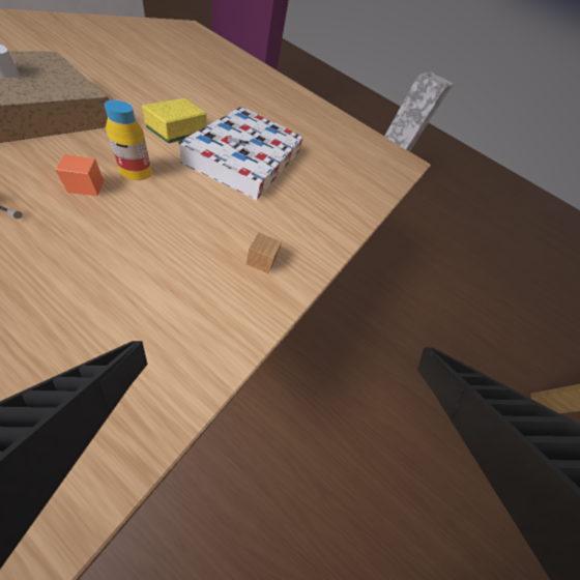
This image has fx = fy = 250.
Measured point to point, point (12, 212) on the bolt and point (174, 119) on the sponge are 10.6 in apart.
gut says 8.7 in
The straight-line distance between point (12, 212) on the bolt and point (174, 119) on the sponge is 10.6 in.
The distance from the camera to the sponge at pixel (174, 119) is 16.2 in.
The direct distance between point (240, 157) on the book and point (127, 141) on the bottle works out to 6.3 in.
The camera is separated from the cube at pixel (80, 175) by 11.9 in.
